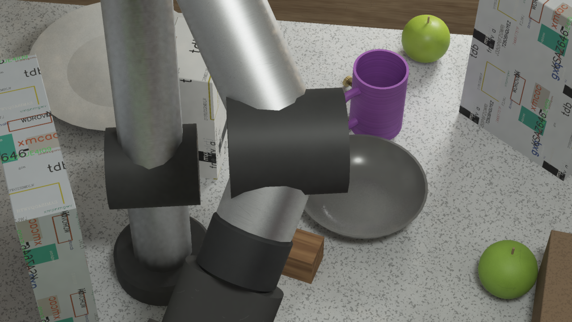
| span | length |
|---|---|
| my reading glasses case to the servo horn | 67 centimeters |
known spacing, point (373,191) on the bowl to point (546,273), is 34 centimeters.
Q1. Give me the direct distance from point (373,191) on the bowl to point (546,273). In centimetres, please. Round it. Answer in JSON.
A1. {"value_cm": 34}

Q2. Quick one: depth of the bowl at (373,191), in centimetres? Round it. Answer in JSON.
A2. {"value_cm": 190}

